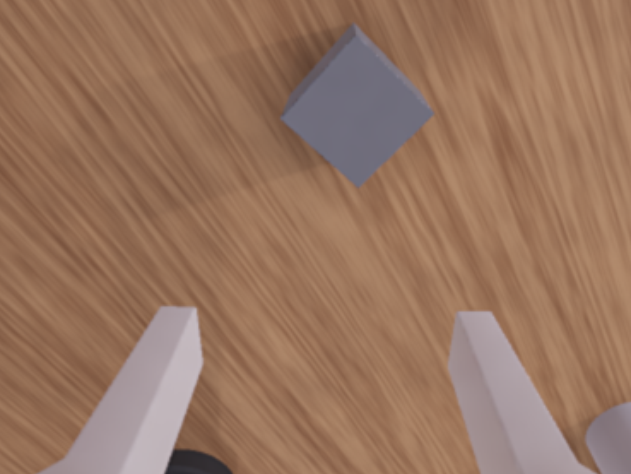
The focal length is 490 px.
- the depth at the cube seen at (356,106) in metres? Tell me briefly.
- 0.243 m.
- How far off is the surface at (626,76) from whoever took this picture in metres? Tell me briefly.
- About 0.28 m.
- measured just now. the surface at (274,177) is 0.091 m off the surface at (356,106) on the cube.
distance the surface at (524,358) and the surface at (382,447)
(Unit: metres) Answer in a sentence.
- It comes to 0.144 m.
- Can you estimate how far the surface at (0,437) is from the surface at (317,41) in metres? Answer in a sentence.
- It comes to 0.418 m.
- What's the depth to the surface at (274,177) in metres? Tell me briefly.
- 0.309 m.
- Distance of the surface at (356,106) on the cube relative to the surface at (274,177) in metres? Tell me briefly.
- Based on your figure, 0.091 m.
